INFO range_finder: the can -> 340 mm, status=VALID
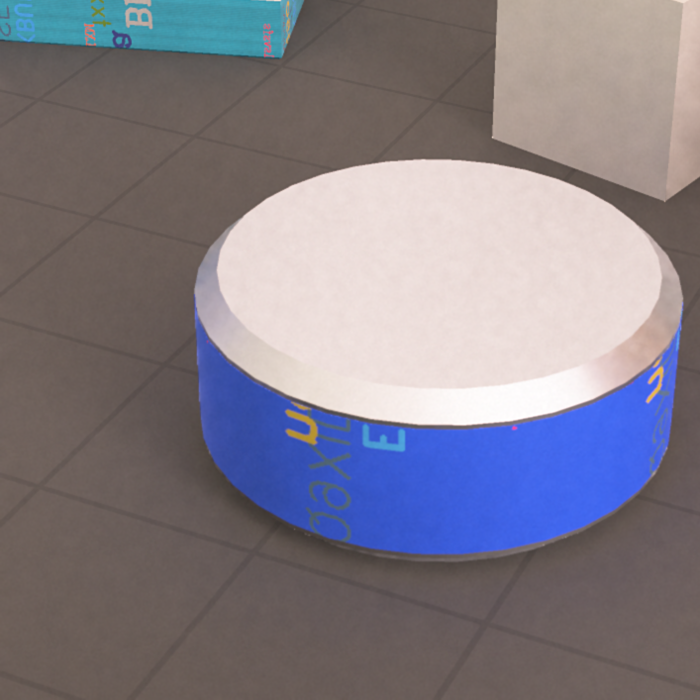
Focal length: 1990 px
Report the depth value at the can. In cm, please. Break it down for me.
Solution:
Distance = 34.0 cm (from the question)
So the depth is 34.0 cm.
